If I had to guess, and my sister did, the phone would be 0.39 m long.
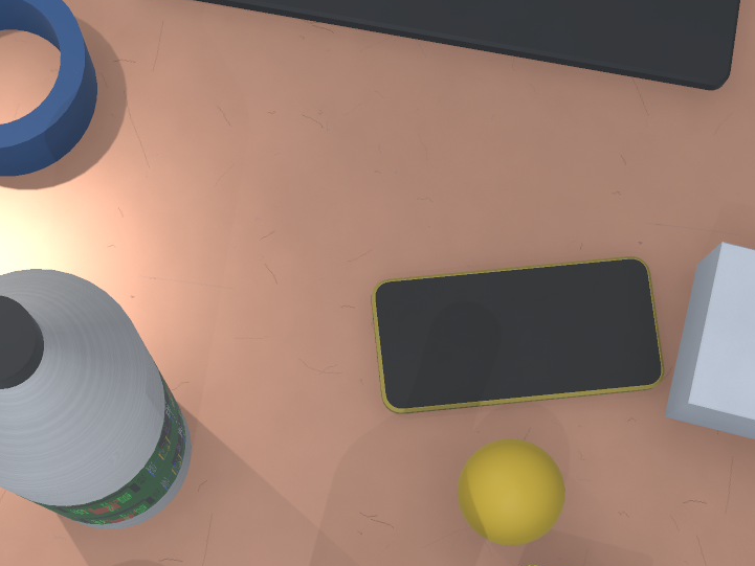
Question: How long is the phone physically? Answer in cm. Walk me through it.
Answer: Distance ≈ 79.2 cm
Edge pixels: (376, 348), (657, 321)
Size in pixels = √((657 − 376)² + (348 − 321)²) = 282 px
Focal length ≈ 1420 px
Real size = distance × size in pixels / focal length = 79.2 × 282 / 1420 = 15.7 cm
